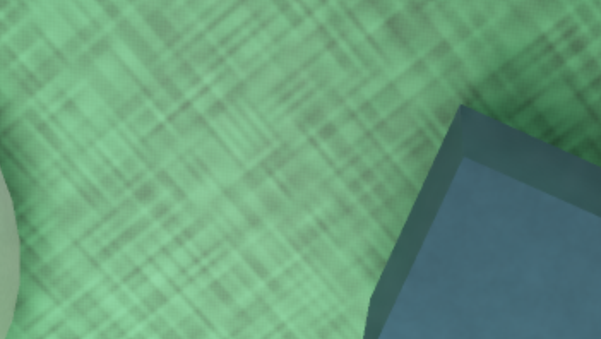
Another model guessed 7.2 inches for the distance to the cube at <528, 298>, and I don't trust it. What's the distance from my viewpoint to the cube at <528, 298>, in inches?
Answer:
5.2
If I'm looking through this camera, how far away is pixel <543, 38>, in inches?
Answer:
6.1
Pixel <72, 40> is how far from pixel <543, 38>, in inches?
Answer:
2.5
